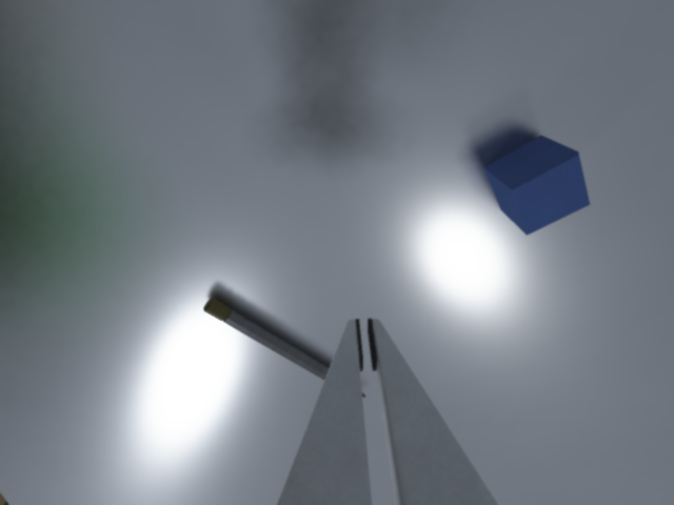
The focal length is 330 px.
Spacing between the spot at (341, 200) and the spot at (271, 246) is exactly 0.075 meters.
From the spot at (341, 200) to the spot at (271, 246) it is 0.075 meters.
